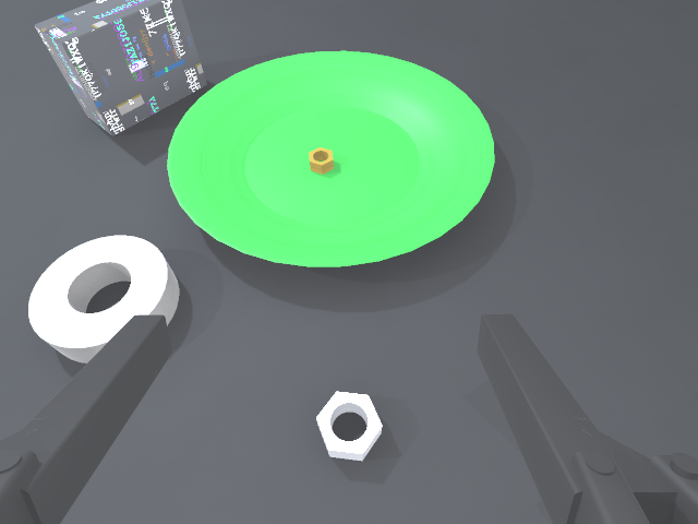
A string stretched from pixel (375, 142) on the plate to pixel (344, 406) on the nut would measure 194 millimeters.
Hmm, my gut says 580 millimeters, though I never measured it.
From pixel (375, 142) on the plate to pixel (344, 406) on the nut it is 194 millimeters.
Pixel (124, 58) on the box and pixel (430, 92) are 221 millimeters apart.
